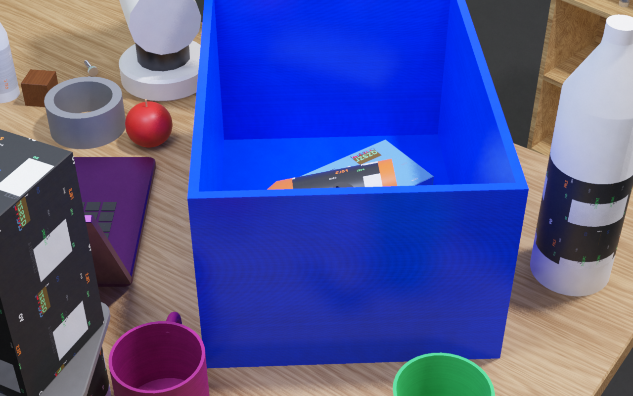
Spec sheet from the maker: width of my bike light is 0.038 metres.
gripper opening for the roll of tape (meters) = 0.097
